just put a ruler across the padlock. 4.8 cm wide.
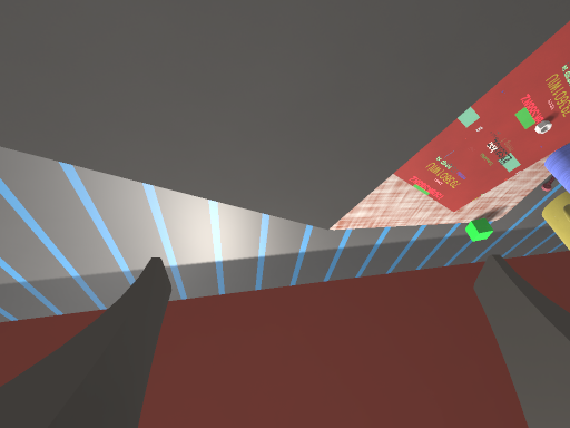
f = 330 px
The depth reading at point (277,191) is 21.1 cm.
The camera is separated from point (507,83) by 24.1 cm.
